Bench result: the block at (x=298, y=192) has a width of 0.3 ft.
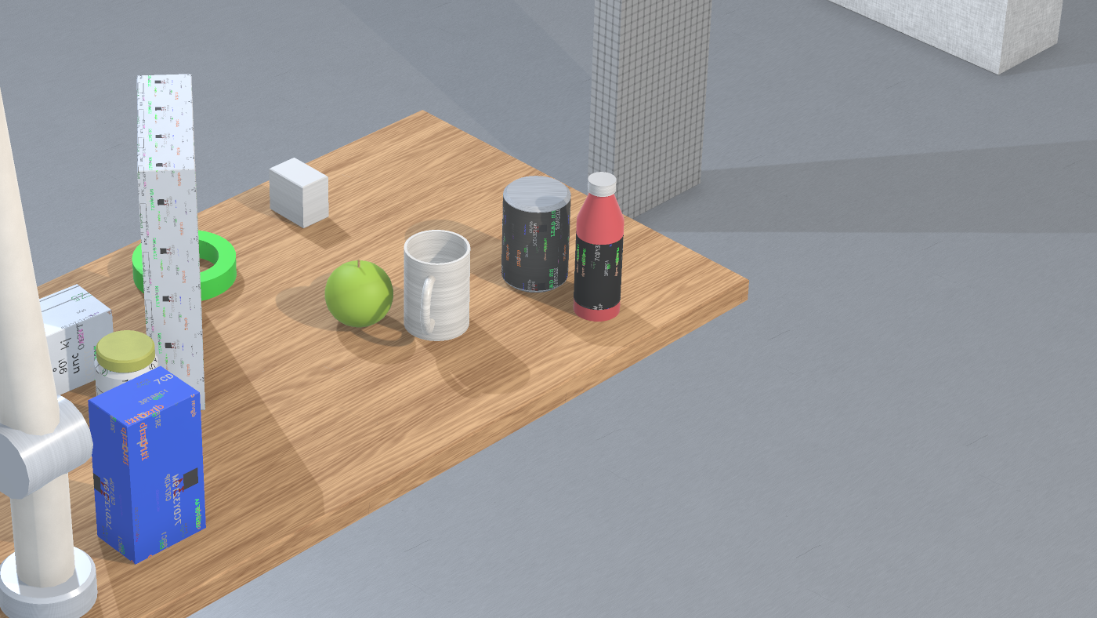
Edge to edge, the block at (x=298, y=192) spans 0.3 ft.
